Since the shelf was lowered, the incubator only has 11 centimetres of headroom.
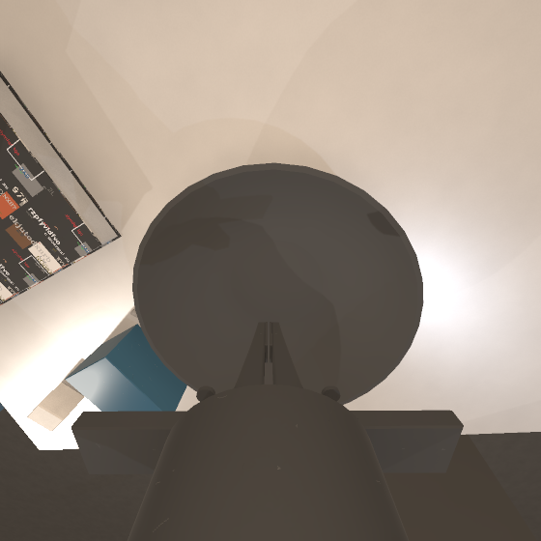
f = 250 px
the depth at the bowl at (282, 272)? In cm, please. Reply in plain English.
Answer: Maybe 19.3 centimetres.
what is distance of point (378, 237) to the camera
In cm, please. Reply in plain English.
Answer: Depth: 14.5 centimetres.
